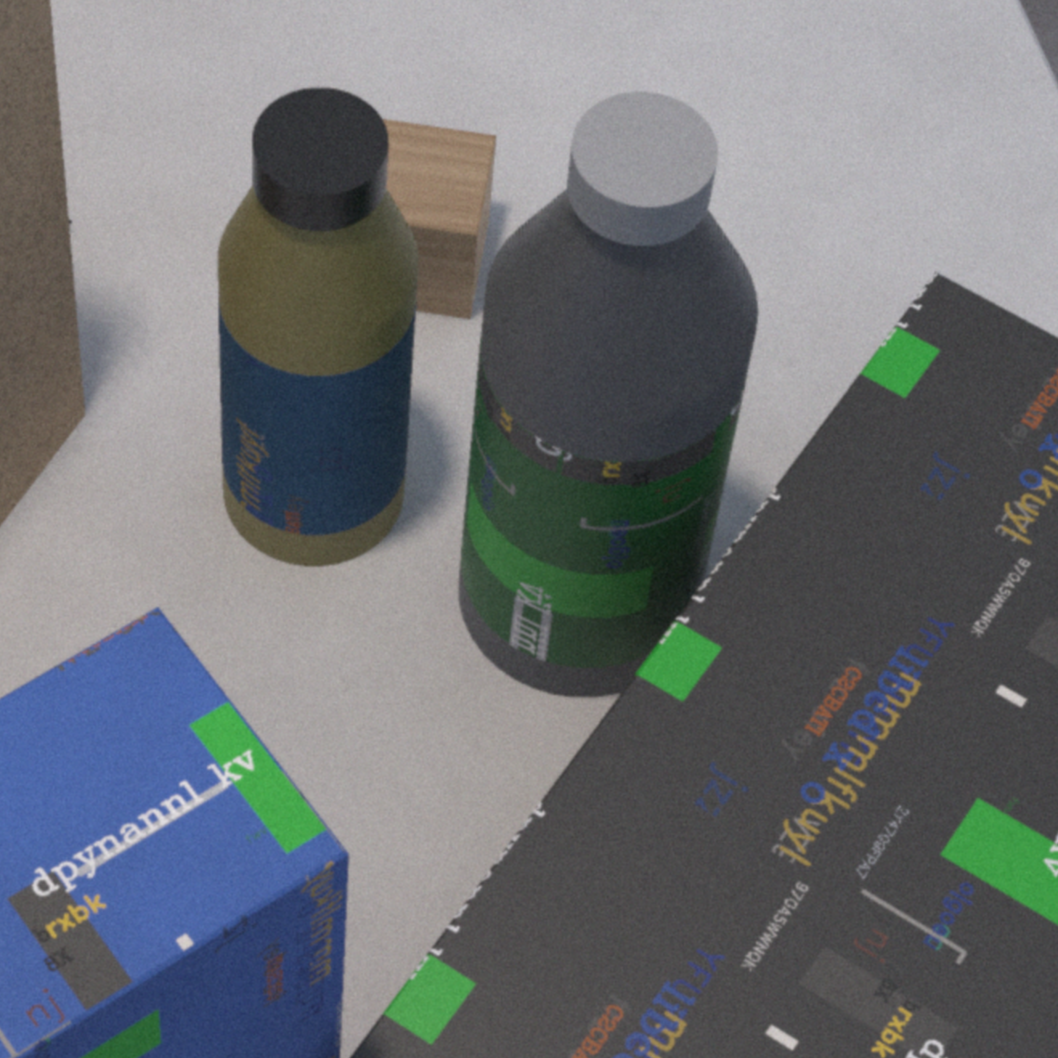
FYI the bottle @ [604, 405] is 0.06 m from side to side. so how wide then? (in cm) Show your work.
Real size ≈ 6.0 cm (given)
Answer: 6.0 cm
